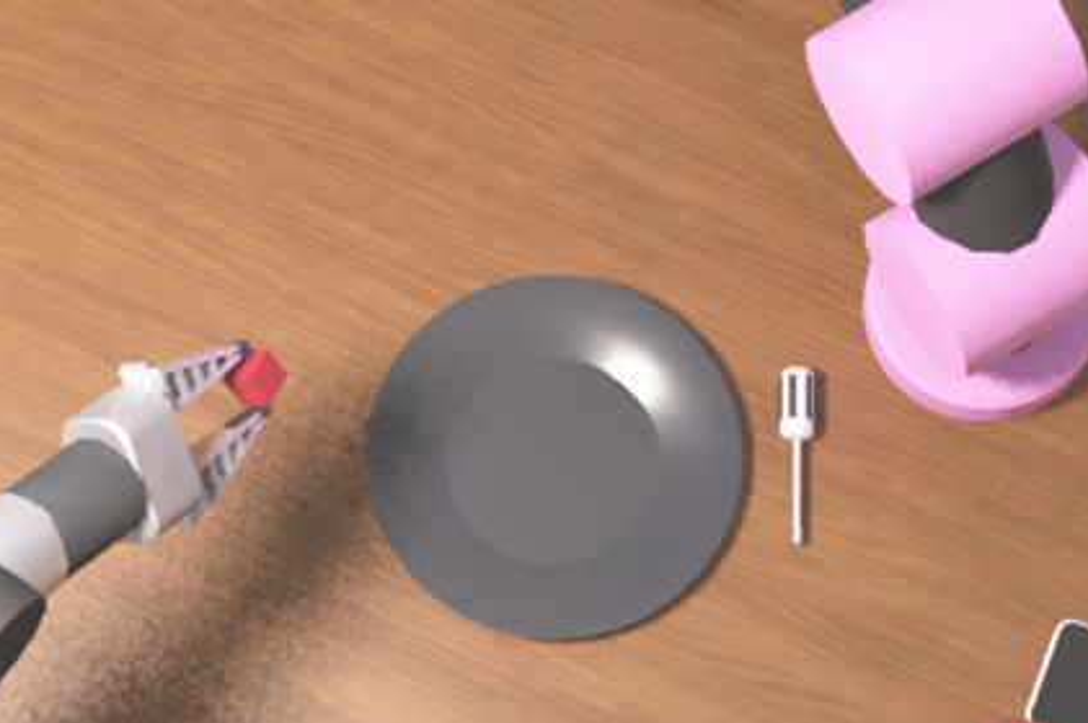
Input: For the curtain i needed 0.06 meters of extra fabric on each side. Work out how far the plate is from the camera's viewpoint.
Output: around 2.8 meters
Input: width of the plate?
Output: around 0.22 meters
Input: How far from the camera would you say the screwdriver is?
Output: around 2.79 meters
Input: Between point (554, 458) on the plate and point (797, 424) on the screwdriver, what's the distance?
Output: around 0.15 meters
